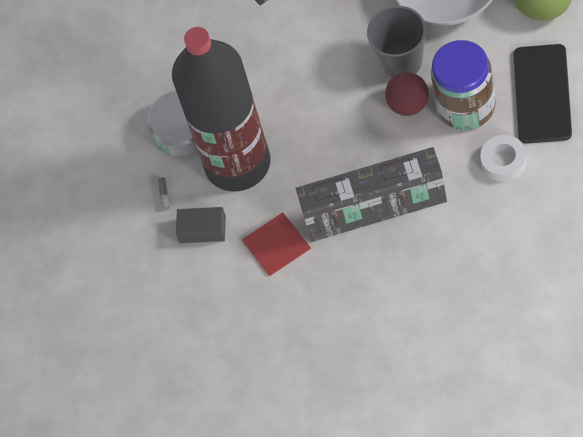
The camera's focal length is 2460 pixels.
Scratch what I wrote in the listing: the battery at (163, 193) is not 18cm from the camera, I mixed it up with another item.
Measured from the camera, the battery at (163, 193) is 318cm away.
